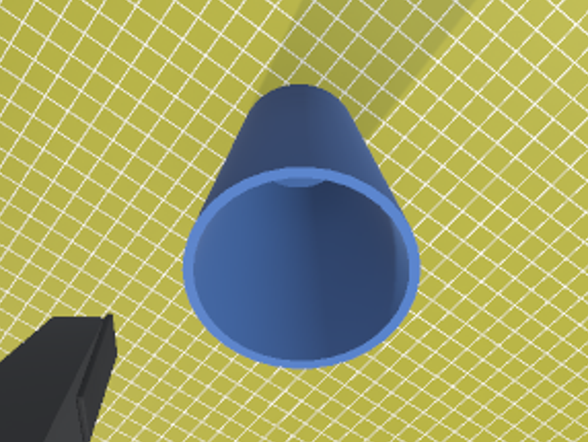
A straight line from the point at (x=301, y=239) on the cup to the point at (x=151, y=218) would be 77 millimeters long.
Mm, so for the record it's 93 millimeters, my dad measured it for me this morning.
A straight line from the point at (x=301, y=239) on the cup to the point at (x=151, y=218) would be 93 millimeters long.
